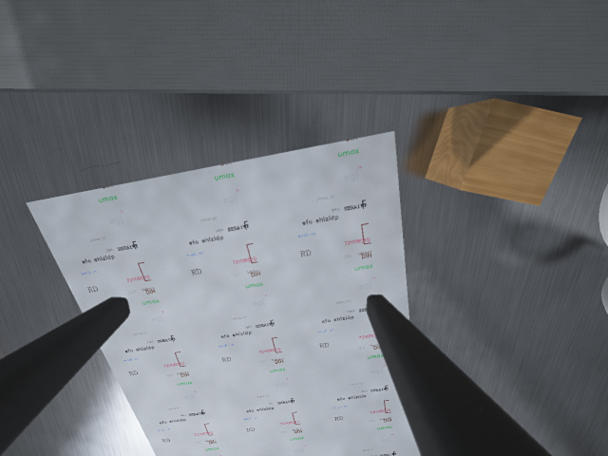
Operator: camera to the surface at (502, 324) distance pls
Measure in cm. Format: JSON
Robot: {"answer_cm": 17.9}
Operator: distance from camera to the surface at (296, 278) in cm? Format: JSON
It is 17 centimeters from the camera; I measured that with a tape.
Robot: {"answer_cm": 17}
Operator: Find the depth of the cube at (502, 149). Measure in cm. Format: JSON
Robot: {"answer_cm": 11.1}
